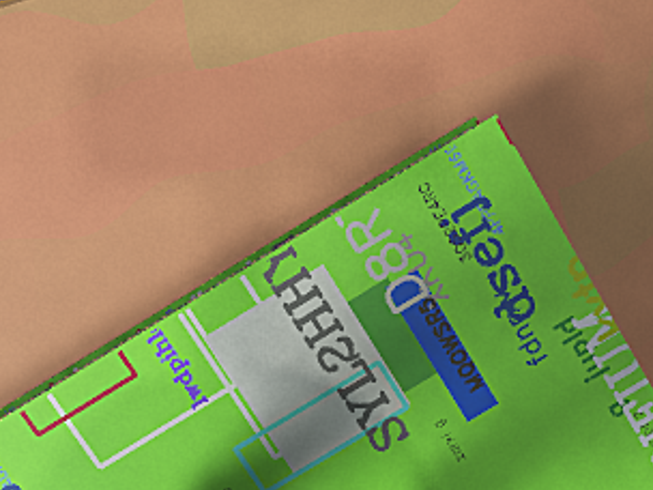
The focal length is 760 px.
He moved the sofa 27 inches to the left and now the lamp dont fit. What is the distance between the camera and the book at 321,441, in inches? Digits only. 6.2
